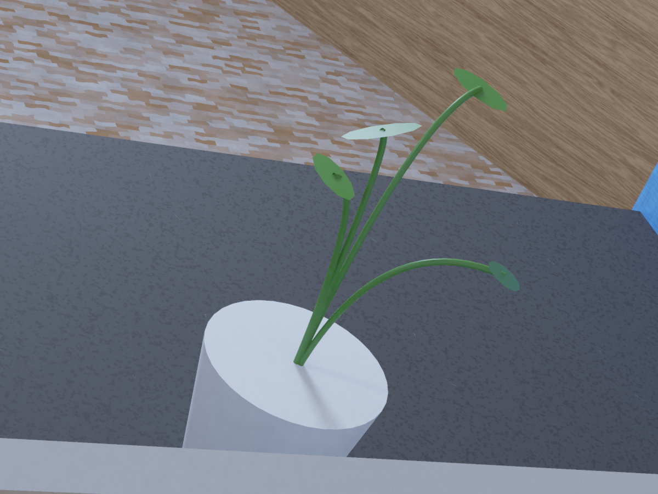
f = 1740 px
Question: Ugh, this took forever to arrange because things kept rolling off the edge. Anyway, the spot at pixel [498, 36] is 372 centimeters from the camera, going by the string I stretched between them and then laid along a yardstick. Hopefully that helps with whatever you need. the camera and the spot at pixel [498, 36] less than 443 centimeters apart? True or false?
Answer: true

